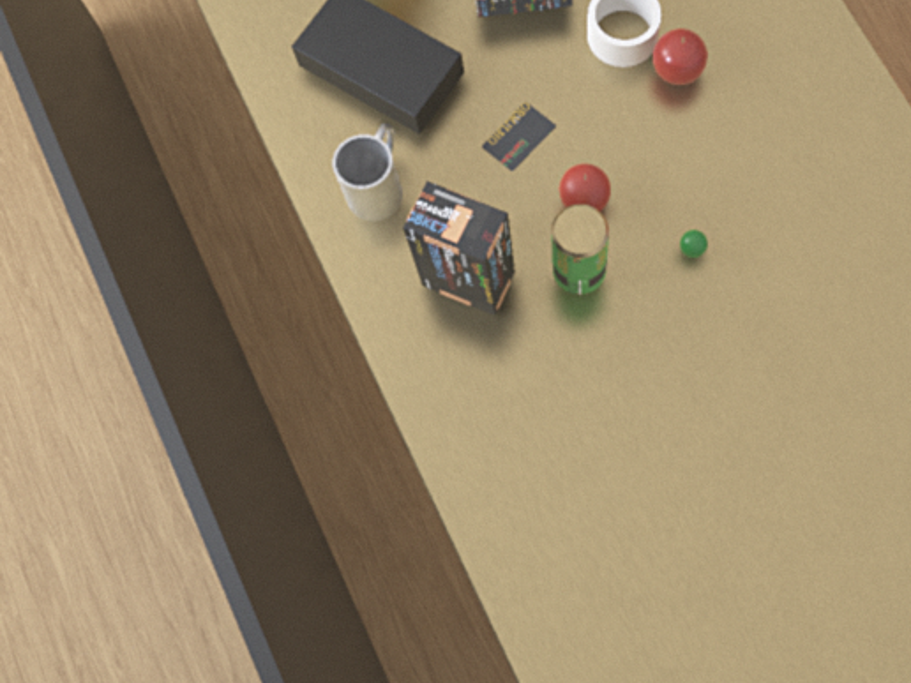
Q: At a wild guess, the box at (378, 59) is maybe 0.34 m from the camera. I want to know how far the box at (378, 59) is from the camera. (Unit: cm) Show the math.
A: Physical span ≈ 19.7 cm
Opposite edges: (311, 20), (445, 96)
Span in the image = √((445 − 311)² + (96 − 20)²) = 154 px
Focal length ≈ 1190 px
Depth = focal length × physical span / span in the image = 1190 × 19.7 / 154 = 152.2 cm
